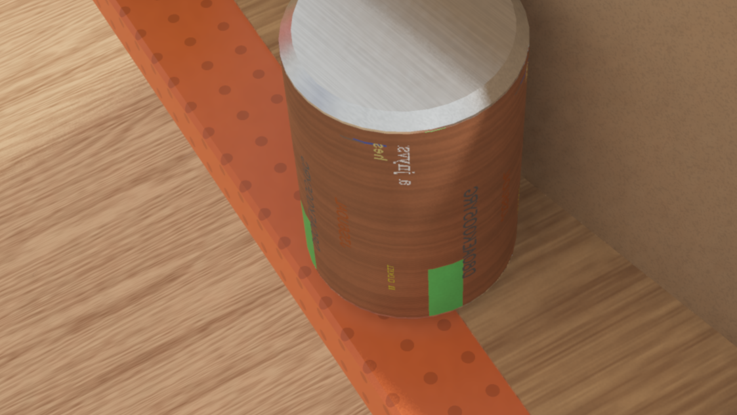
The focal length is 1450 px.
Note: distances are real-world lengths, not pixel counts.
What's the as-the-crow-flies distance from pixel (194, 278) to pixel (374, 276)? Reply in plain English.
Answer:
I get 107.8cm.
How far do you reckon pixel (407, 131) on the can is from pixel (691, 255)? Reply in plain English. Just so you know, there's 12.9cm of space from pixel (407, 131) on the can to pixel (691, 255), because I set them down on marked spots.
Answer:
It's 12.9cm, as stated.
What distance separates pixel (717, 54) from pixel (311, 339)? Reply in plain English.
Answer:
Straight line: 120.1cm.
